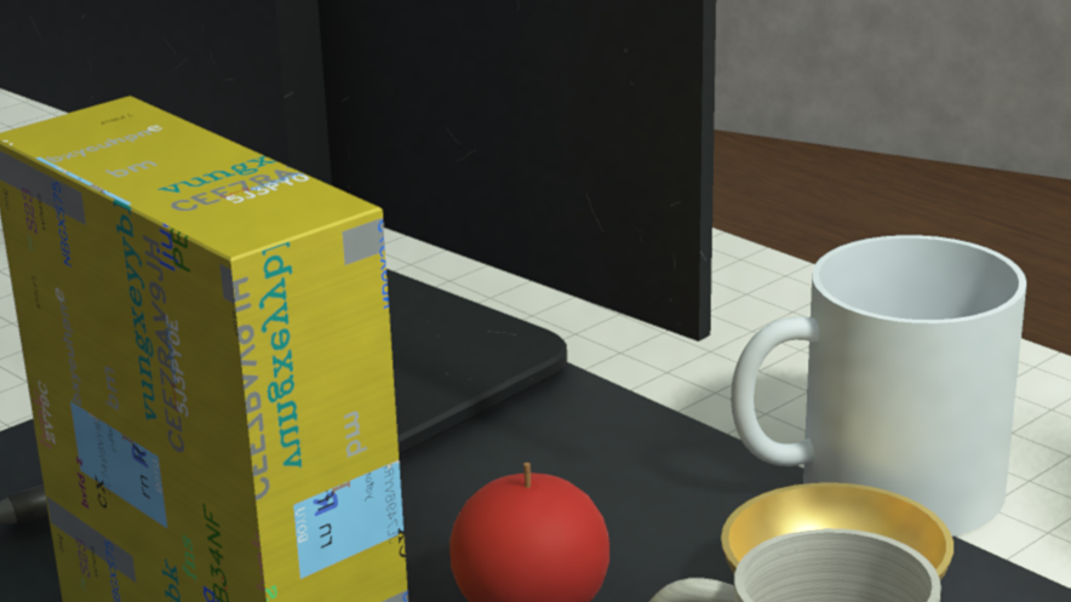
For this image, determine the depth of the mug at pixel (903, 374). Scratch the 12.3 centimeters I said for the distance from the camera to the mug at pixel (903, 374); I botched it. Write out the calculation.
Physical size ~ 11.9 cm
Edge pixels: (735, 366), (1014, 393)
Size in the image = sqrt((1014 - 735)**2 + (393 - 366)**2) = 280 px
Focal length ~ 2180 px
Distance = focal length * physical size / size in the image = 2180 * 11.9 / 280 = 92.7 cm
